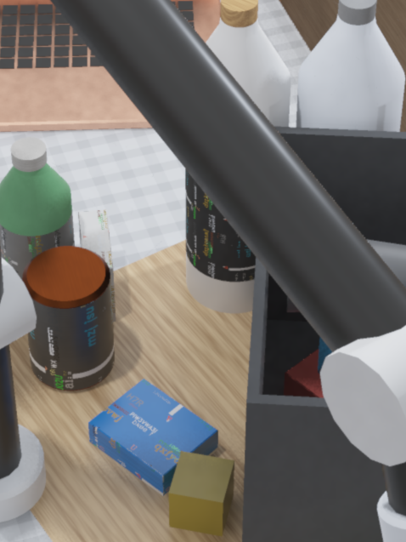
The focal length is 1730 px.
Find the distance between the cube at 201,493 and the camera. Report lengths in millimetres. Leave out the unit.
1363

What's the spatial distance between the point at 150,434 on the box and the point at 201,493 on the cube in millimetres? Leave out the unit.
89

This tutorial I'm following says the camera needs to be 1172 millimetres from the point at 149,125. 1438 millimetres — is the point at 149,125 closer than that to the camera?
no

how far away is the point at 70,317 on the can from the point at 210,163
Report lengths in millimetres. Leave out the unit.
557

